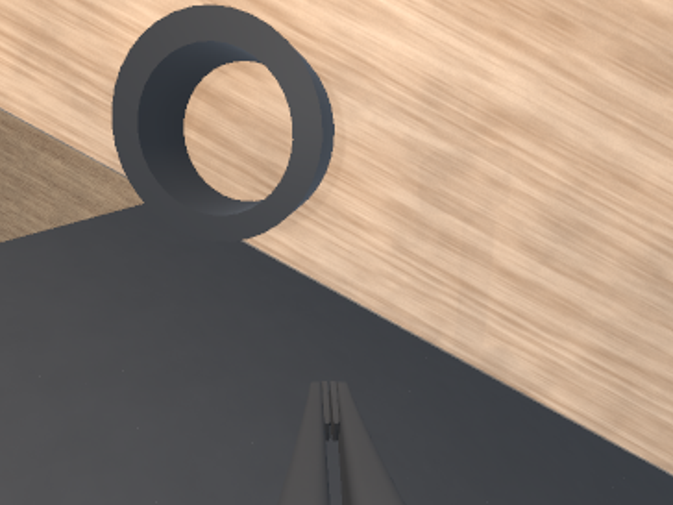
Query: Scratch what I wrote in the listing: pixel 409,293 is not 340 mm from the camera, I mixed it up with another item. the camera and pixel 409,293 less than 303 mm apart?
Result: Yes.
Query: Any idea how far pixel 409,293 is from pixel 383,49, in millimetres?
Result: About 134 mm.
